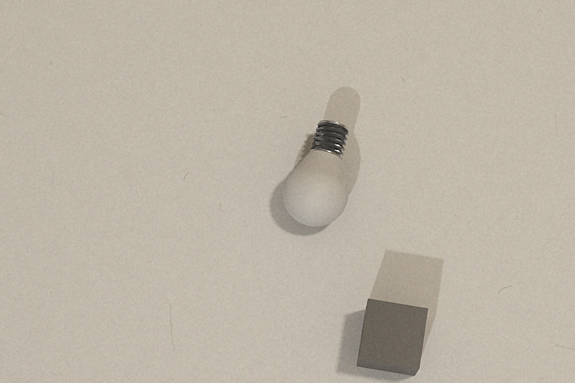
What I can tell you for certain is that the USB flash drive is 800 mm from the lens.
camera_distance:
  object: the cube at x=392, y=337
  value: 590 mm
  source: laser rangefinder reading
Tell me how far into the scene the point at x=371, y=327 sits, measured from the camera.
Roughly 592 mm
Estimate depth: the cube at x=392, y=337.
590 mm
